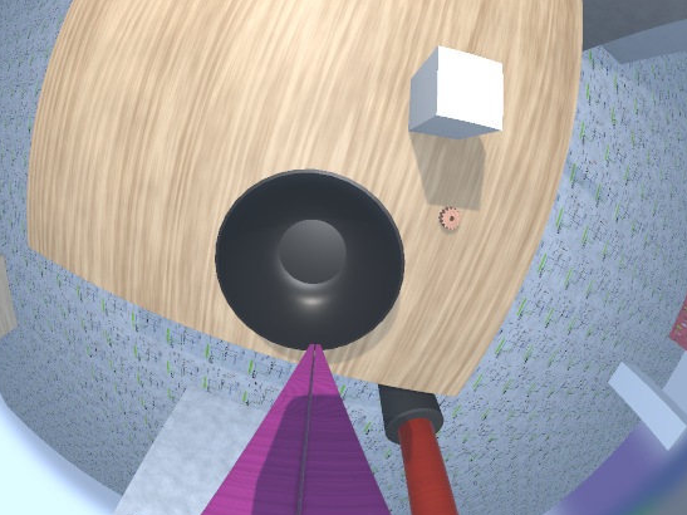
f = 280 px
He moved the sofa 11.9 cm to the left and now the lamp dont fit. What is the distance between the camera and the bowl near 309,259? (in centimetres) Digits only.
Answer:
29.6
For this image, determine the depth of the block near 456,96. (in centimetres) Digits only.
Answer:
17.3
